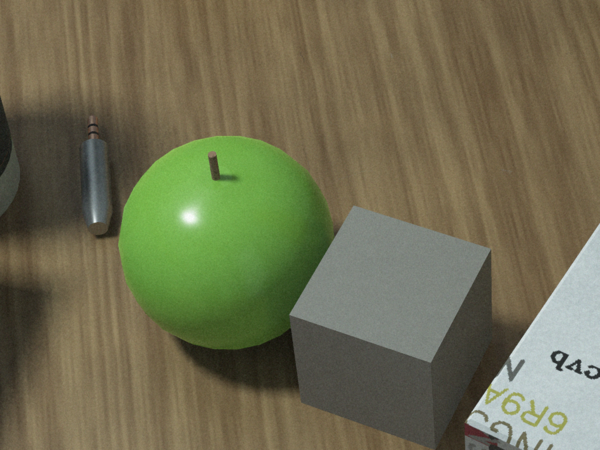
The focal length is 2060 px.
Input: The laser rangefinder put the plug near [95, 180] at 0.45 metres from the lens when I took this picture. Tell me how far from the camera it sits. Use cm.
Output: 45 cm
